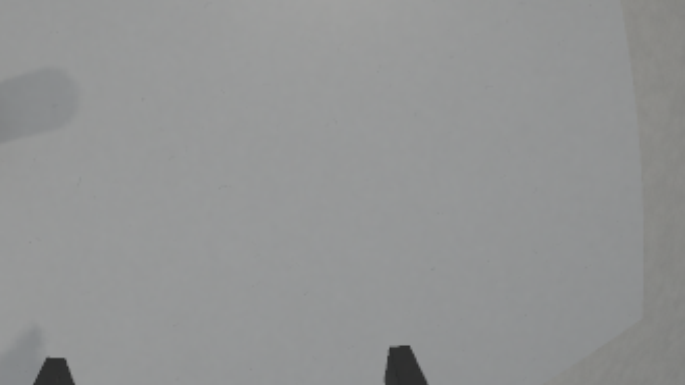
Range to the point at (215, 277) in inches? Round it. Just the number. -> 15
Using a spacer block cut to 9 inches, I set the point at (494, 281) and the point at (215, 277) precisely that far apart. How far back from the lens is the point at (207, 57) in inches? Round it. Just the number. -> 13
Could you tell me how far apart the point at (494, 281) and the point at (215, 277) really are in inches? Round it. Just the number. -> 9
